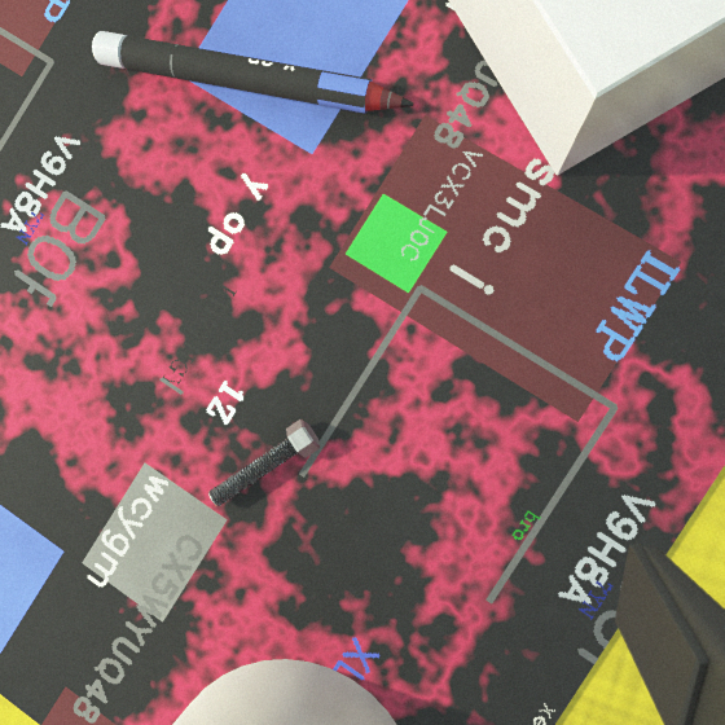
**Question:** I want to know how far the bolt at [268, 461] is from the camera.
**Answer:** approx. 20.6 centimetres

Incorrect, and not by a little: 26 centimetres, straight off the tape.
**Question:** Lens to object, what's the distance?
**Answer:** 26 centimetres

